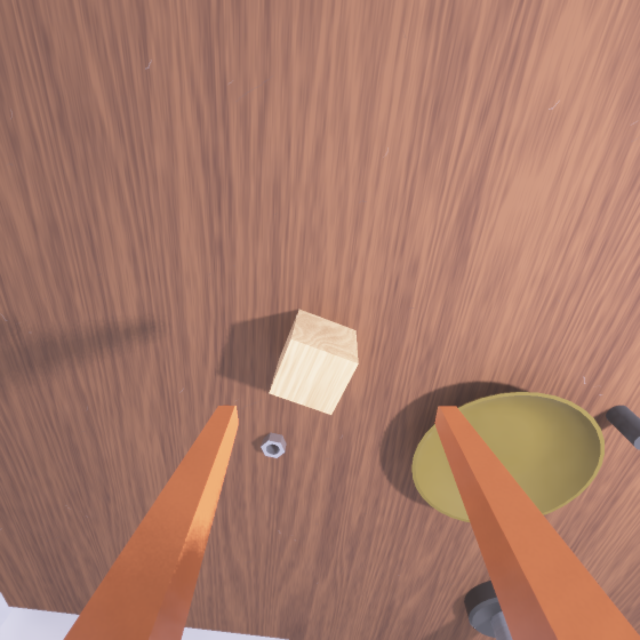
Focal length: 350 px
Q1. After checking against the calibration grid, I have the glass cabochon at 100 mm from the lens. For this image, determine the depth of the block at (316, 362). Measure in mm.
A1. 231 mm

